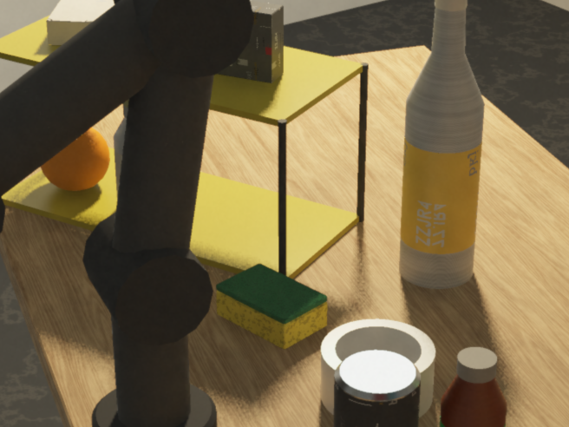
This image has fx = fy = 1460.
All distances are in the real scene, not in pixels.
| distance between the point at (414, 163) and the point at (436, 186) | 3.1cm |
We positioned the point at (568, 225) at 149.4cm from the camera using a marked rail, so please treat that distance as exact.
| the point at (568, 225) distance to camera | 149.4cm |
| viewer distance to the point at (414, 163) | 133.4cm |
